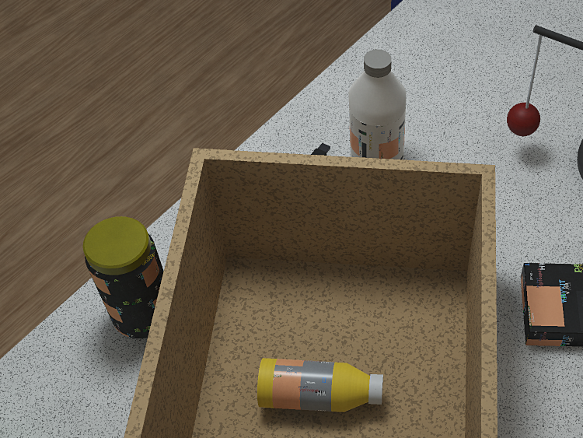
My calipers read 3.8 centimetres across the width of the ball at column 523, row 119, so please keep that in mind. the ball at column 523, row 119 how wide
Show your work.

Physical span = 3.8 cm (from the question)
Answer: 3.8 cm
